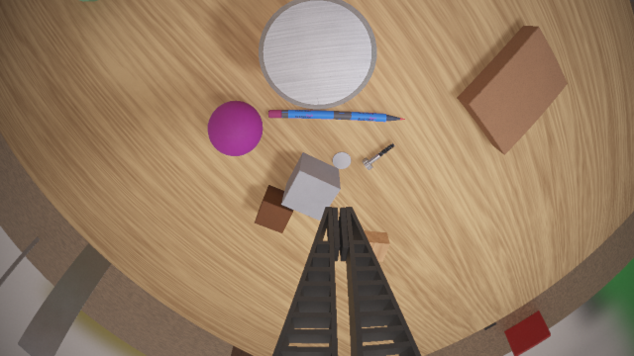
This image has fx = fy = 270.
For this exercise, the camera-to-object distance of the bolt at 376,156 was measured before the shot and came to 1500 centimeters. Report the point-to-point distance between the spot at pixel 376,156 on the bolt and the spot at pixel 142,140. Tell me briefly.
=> Roughly 29.6 centimeters.
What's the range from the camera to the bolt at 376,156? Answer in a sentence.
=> 1500 centimeters can't be right. It looks like about 29 centimeters.
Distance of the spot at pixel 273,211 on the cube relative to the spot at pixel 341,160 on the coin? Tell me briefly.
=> Approximately 9.5 centimeters.
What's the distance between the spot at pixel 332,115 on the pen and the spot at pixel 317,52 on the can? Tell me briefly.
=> Around 12.2 centimeters.
